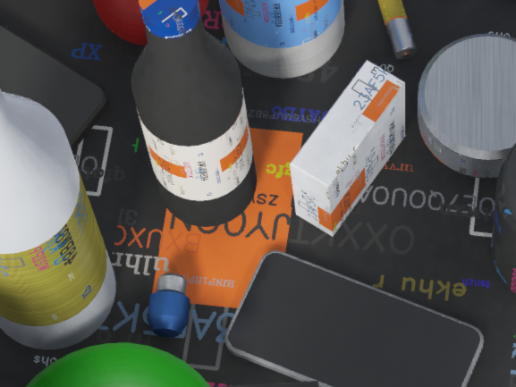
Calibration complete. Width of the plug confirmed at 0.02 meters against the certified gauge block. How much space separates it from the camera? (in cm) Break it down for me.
Real size = 2.0 cm (as stated)
Opposite edges: (150, 302), (189, 307)
Apparent size = √((189 - 150)² + (307 - 302)²) = 39 px
Focal length ≈ 2120 px
Distance = focal length · real size / apparent size = 2120 · 2.0 / 39 = 108.7 cm
